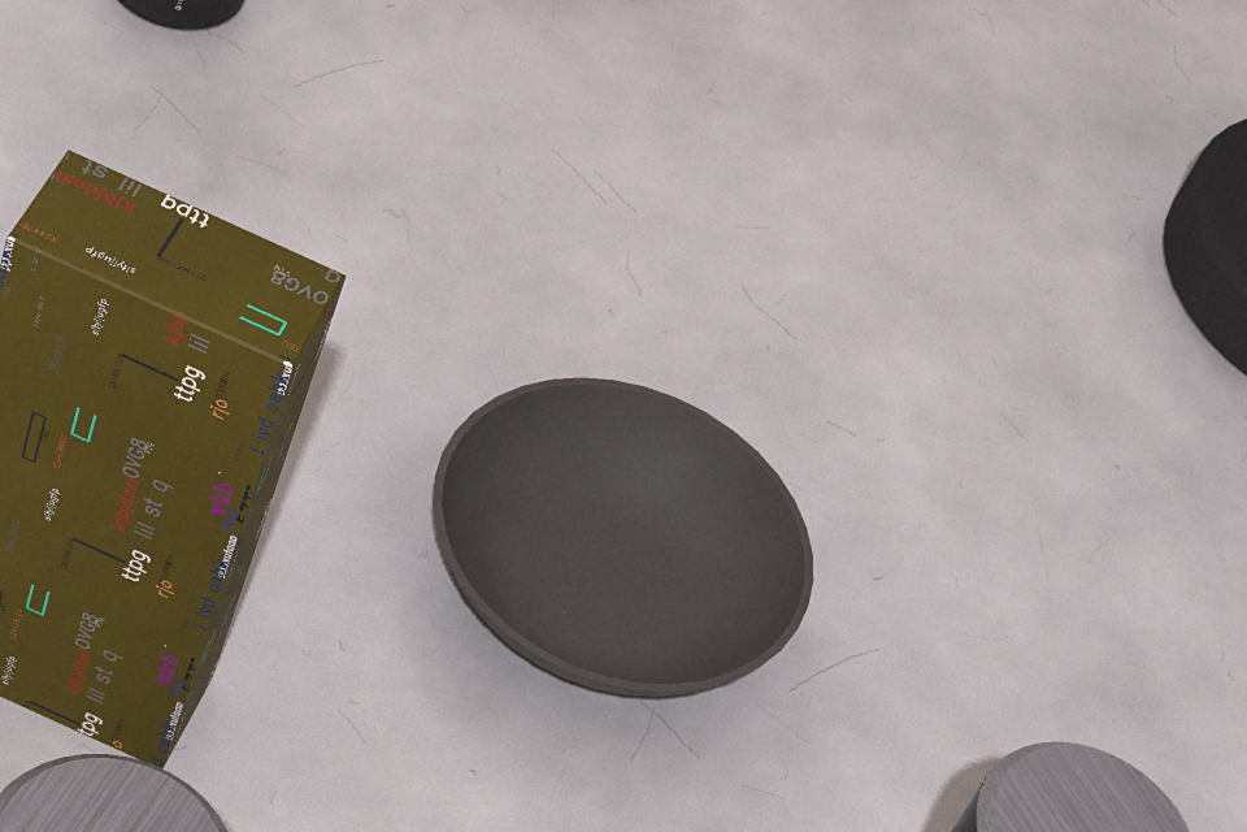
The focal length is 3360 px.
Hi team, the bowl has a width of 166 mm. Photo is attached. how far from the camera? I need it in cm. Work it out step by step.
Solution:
True size ≈ 16.6 cm (given)
Edge pixels: (445, 450), (798, 626)
Size in pixels = √((798 − 445)² + (626 − 450)²) = 394 px
Distance = focal length × true size / size in pixels = 3360 × 16.6 / 394 = 141.6 cm
